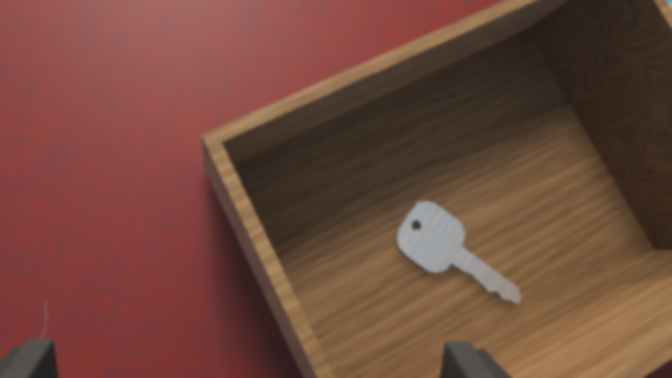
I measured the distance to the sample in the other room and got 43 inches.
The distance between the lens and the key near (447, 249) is 7 inches.
